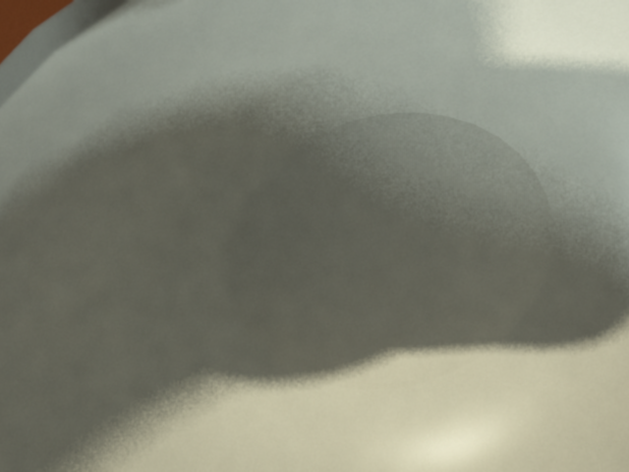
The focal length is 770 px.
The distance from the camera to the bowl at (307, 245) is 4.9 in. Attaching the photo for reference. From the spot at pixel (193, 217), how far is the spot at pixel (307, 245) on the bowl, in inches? approximately 0.8 in
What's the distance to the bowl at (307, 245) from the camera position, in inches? 4.9 in
